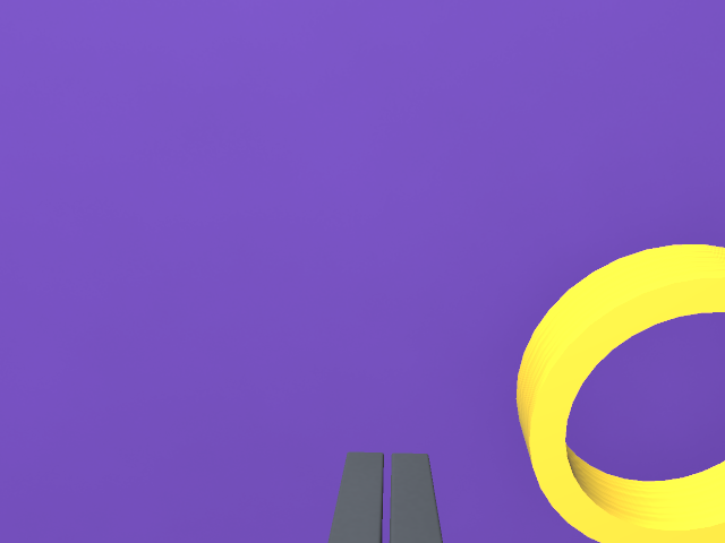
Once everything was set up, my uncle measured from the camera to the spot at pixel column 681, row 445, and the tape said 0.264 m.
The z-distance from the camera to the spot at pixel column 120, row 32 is 0.214 m.
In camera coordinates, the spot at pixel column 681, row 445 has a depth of 0.264 m.
